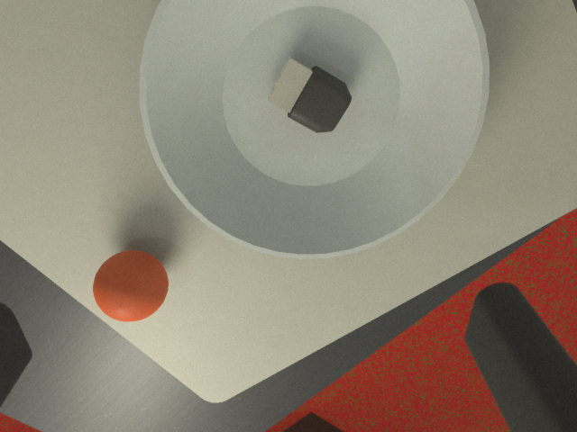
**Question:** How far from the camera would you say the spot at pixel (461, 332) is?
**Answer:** 1128mm.

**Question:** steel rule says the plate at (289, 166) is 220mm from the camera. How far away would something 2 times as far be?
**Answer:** 440mm.

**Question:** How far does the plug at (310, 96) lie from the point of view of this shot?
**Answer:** 190mm.

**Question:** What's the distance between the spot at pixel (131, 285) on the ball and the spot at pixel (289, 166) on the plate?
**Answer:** 103mm.

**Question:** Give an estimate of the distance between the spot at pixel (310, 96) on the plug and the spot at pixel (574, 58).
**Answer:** 131mm.

